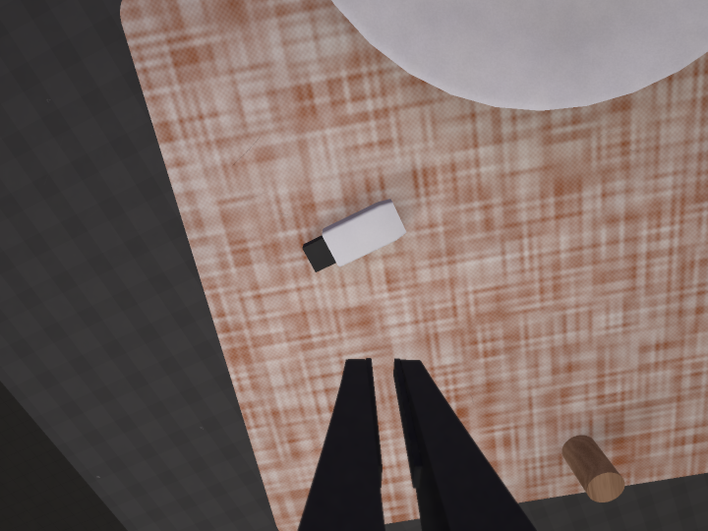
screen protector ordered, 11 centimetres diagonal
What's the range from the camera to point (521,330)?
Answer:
about 24.1 centimetres
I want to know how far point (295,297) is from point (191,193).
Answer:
about 7.1 centimetres
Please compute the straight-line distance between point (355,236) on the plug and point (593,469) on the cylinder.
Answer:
about 17.8 centimetres
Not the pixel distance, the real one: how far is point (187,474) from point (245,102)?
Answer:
about 21.3 centimetres
